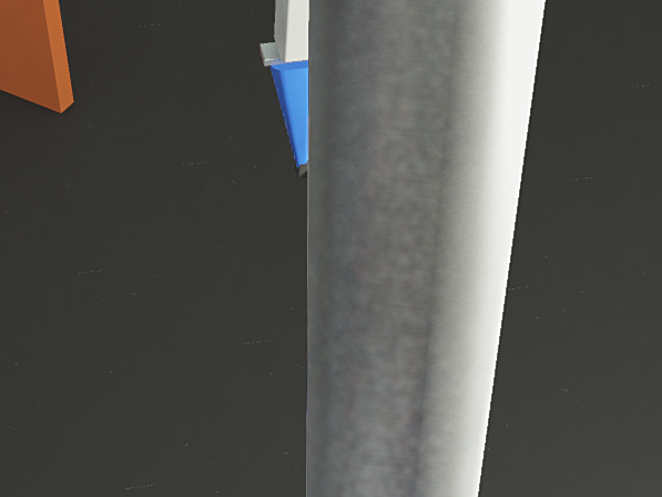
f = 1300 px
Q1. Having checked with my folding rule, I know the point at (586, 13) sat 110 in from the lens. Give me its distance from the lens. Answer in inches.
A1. 110 in

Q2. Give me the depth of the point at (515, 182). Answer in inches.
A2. 18.1 in

